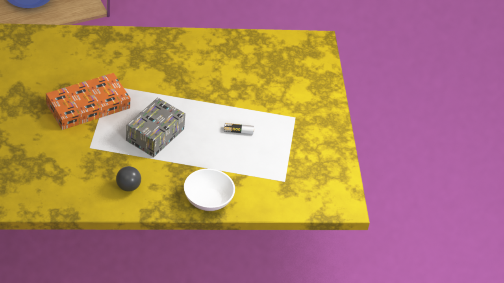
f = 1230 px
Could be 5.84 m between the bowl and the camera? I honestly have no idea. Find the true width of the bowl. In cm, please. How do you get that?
Depth ~ 277.6 cm
Endpoints: (184, 186), (234, 192)
Size in pixels = sqrt((234 - 184)**2 + (192 - 186)**2) = 50 px
Real size = depth * size in pixels / focal length = 277.6 * 50 / 1230 = 11.3 cm
